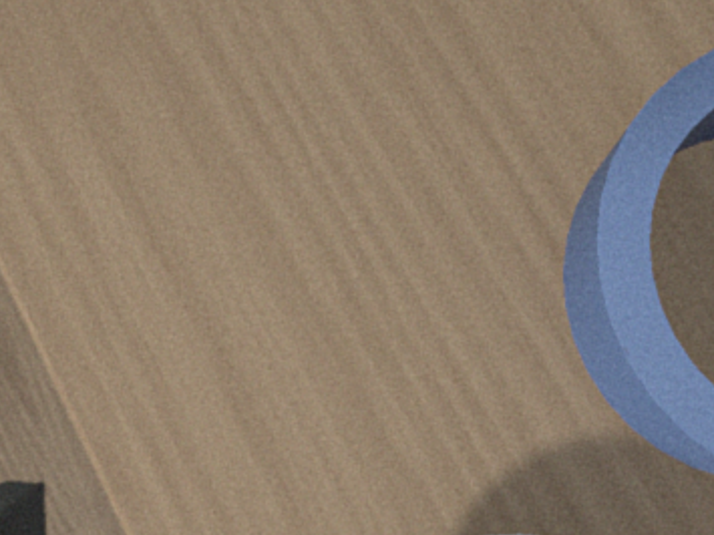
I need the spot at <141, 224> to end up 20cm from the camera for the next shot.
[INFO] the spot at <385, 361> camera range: 25cm
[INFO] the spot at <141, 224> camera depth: 25cm
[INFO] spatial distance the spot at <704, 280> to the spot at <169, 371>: 13cm
